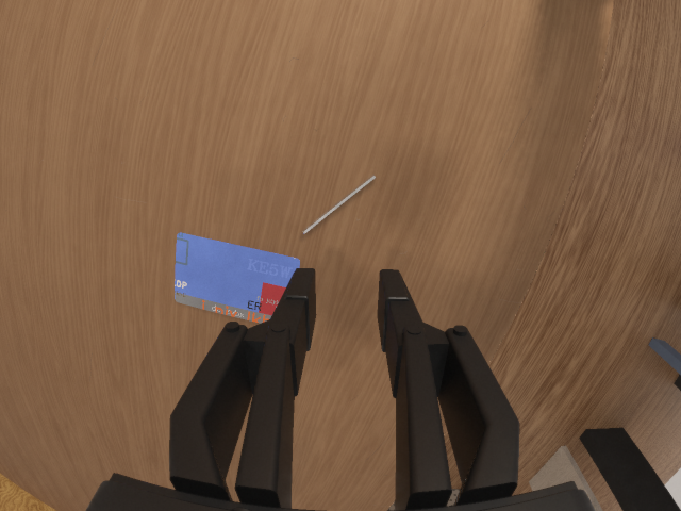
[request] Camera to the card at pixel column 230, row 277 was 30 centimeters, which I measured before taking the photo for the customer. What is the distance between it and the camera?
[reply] 30 centimeters
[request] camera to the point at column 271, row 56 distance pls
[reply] 23.7 centimeters
